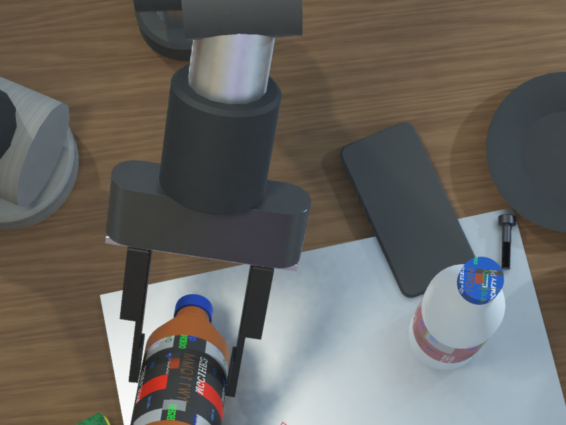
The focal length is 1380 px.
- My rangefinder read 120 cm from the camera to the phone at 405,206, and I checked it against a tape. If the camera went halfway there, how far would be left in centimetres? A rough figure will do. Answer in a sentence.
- That would be 60 cm.
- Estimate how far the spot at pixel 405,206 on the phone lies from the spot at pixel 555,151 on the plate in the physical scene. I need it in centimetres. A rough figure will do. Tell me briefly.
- 14 cm
